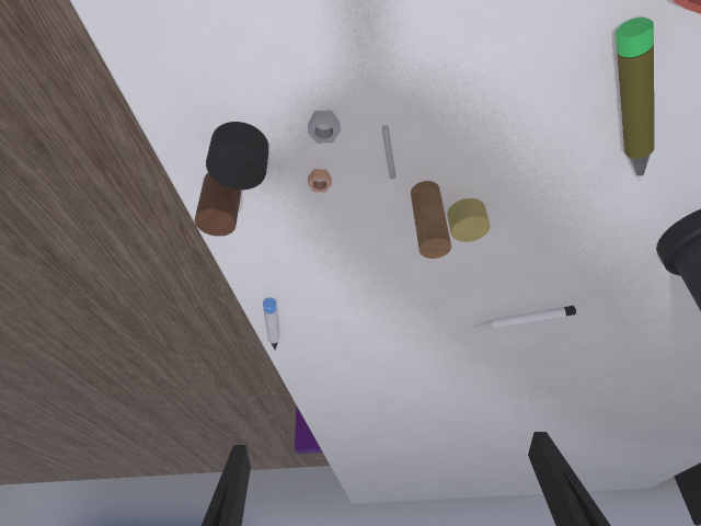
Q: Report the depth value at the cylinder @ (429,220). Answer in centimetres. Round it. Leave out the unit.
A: 34
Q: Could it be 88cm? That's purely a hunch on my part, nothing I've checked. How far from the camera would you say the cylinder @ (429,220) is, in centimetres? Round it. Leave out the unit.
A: 34
